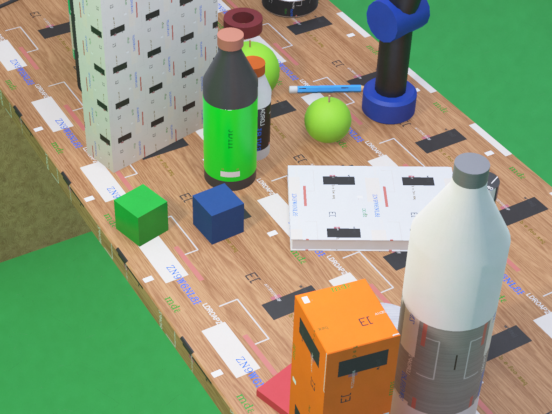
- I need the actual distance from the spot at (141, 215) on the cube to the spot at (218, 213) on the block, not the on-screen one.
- ~87 millimetres
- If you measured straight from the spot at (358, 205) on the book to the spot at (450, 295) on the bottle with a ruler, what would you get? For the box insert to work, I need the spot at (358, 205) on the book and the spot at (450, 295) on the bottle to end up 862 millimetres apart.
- ~386 millimetres
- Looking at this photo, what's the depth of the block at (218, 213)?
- ~1363 millimetres
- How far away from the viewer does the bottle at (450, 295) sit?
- ~1046 millimetres
